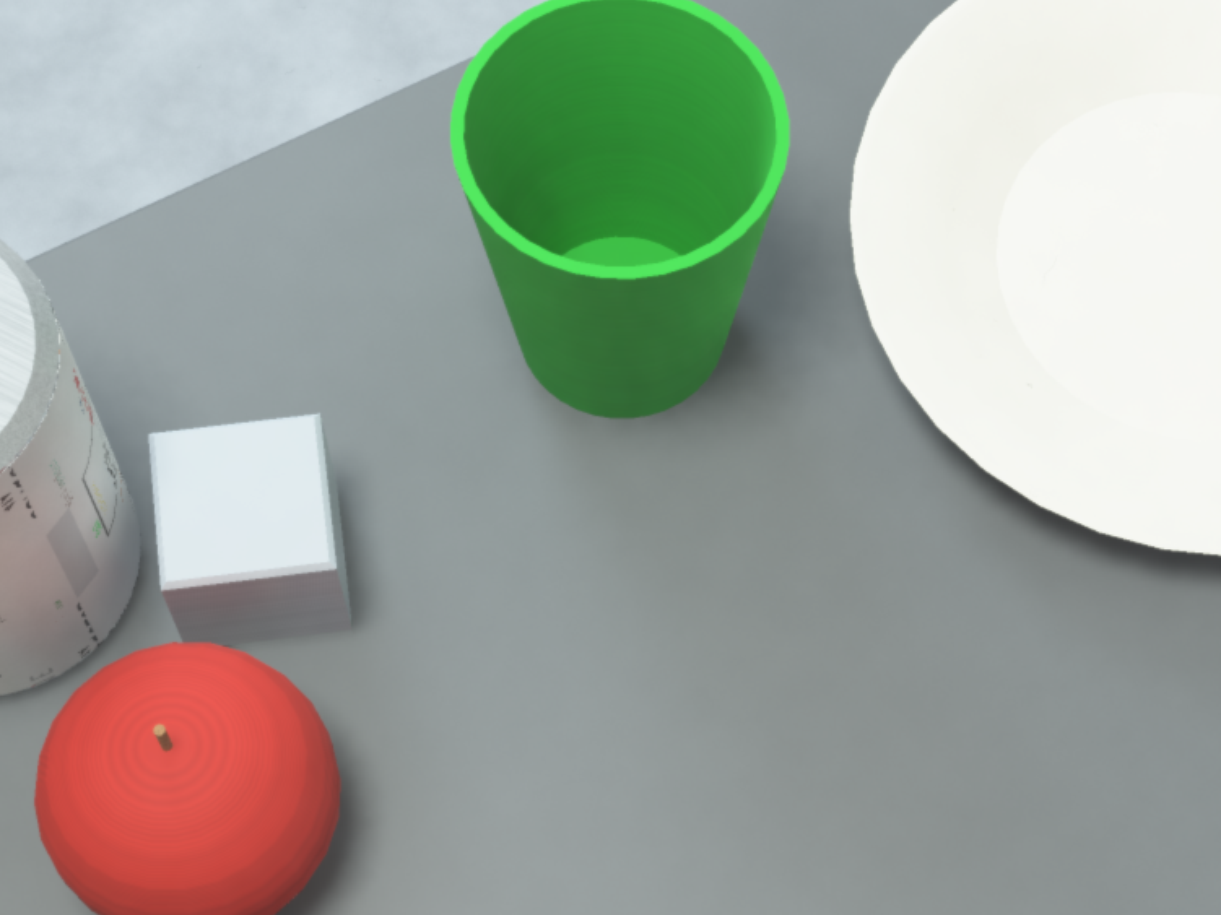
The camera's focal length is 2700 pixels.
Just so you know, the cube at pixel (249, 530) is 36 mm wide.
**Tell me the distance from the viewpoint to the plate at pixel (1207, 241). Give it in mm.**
About 610 mm

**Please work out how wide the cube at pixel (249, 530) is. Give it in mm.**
36 mm

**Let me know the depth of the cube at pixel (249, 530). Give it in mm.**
About 541 mm

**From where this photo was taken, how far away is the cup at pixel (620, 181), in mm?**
About 587 mm

